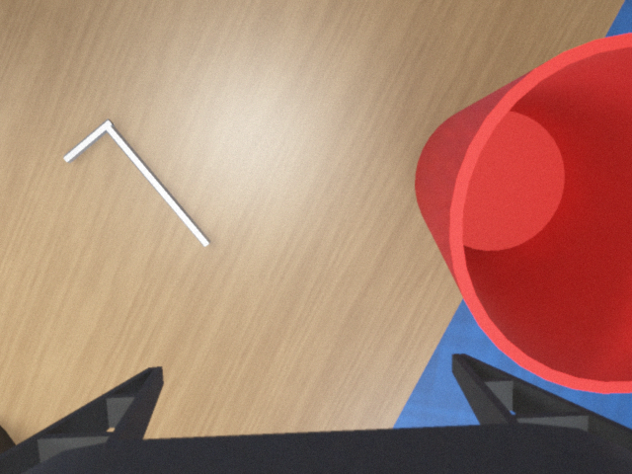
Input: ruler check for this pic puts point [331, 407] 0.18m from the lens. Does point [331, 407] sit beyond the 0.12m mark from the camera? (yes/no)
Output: yes
